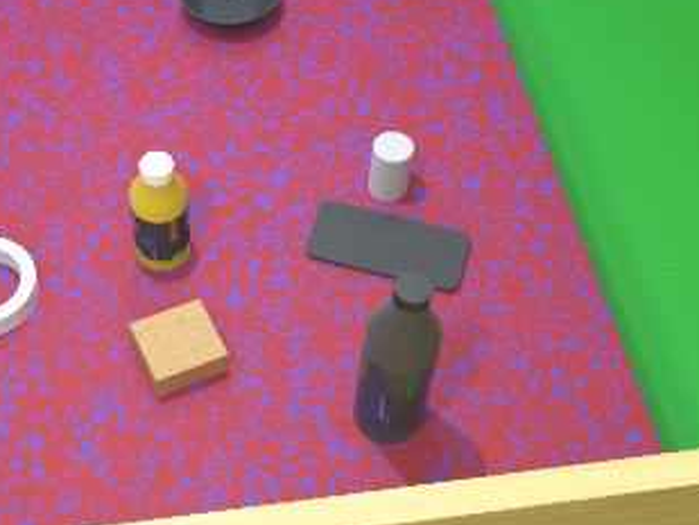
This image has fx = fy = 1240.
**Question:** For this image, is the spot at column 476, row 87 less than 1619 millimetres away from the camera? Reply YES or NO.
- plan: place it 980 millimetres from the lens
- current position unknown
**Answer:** YES.

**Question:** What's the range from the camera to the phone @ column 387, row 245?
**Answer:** Approximately 1216 millimetres.

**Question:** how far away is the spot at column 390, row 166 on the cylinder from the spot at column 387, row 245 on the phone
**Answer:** Approximately 77 millimetres.

